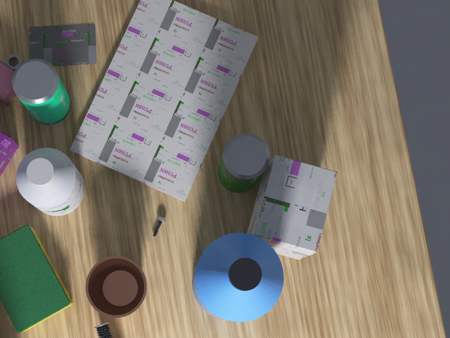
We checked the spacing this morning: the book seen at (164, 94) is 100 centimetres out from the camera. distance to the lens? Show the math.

Depth ≈ 100.0 cm (from the question)
No estimate is needed, so the answer is 100.0 cm.
